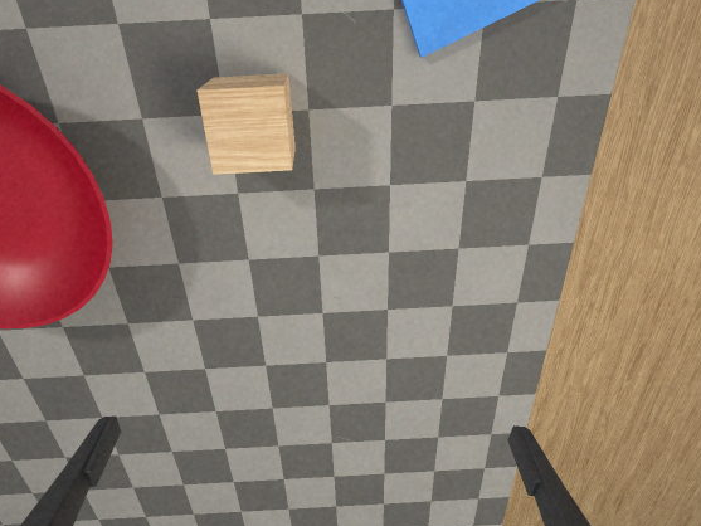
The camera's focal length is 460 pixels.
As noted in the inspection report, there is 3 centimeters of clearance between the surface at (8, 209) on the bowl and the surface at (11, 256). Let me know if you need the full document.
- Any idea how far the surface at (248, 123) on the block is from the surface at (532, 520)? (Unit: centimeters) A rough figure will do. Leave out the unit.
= 199
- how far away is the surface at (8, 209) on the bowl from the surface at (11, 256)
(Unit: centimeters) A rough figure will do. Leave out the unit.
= 3
